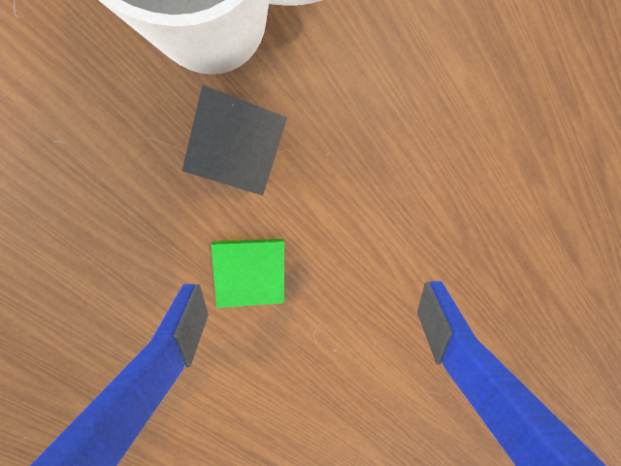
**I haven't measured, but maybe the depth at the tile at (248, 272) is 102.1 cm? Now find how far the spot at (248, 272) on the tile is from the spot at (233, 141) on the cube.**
~10 cm

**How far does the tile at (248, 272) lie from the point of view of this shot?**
~22.4 cm

